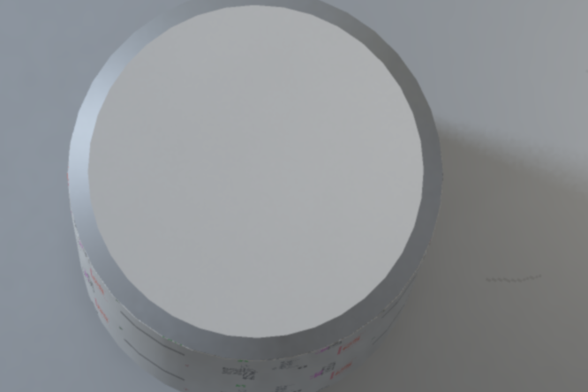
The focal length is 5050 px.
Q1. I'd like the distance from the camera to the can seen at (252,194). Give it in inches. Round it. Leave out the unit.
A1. 39

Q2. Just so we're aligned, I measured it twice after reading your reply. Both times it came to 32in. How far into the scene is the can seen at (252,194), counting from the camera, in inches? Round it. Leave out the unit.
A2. 32

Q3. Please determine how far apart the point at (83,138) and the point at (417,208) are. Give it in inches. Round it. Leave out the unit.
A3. 2

